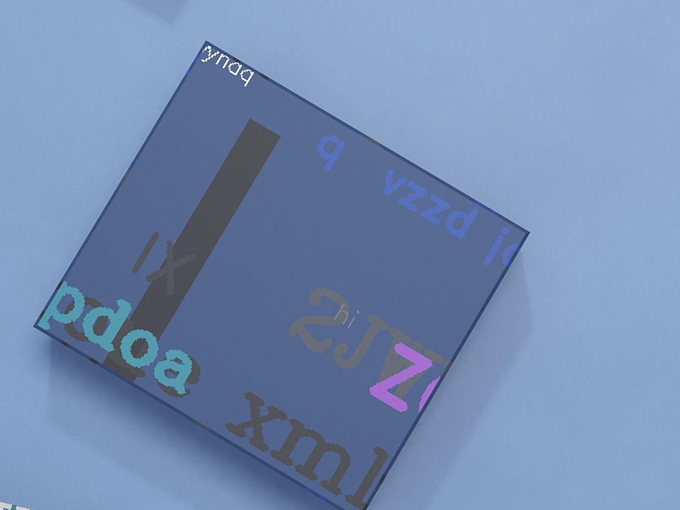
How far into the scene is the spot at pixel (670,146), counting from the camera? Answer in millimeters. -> 457 millimetres
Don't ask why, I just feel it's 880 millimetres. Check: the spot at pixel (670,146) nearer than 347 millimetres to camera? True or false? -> false
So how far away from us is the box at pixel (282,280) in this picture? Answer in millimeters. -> 428 millimetres
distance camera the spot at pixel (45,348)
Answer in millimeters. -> 455 millimetres
